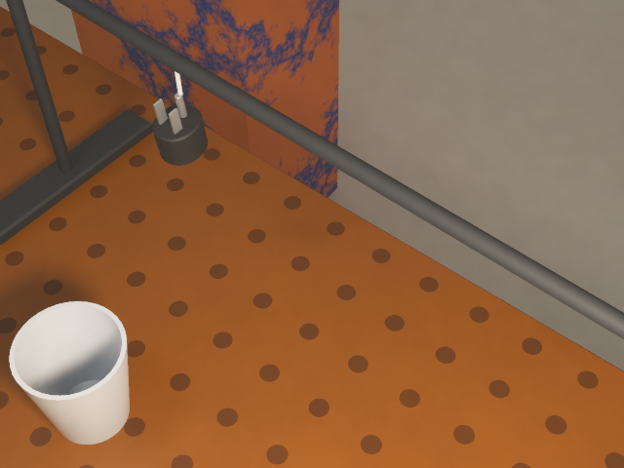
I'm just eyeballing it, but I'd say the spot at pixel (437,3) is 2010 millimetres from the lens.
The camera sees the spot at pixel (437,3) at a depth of 2411 millimetres.
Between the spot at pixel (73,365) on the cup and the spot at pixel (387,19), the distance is 1890 millimetres.
